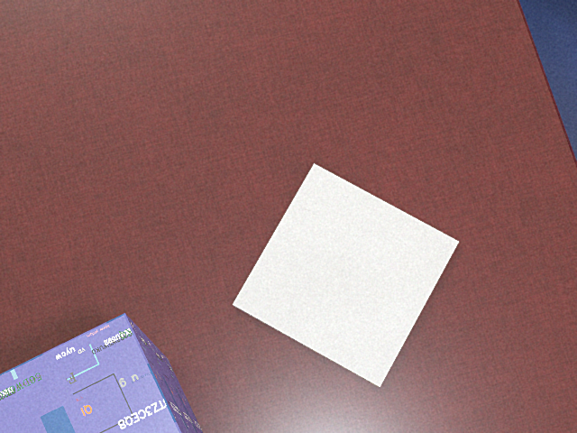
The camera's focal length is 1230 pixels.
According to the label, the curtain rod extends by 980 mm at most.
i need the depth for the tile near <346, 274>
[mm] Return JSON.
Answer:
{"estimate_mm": 690}
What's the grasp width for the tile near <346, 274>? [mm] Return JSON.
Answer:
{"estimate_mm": 93}
